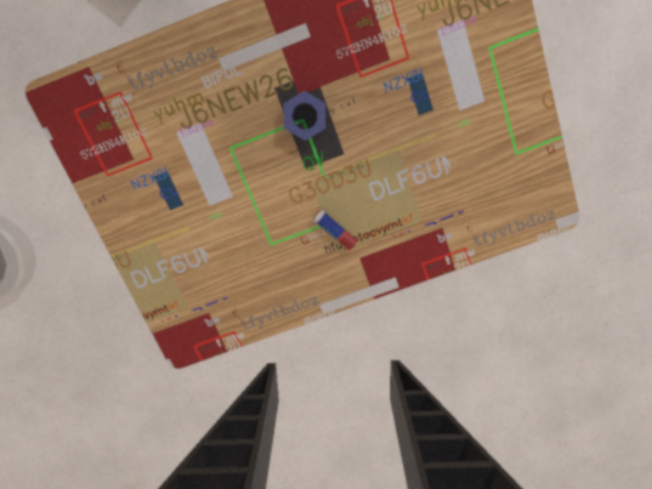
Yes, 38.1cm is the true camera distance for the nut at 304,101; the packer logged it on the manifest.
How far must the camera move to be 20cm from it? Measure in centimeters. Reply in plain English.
That would be 18.1cm.
